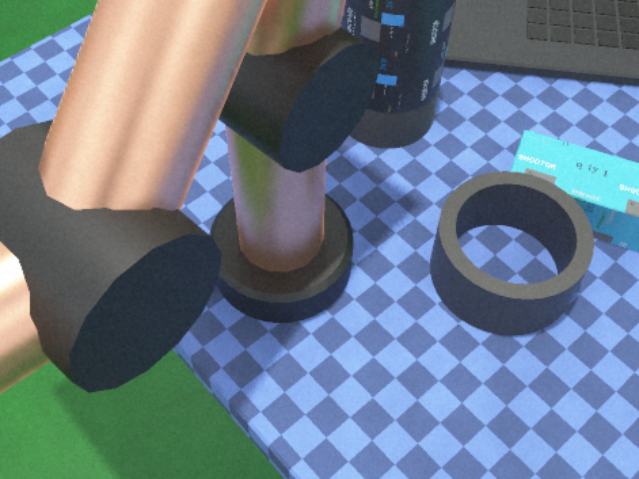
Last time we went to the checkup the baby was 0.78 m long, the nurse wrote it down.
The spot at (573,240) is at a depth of 0.533 m.
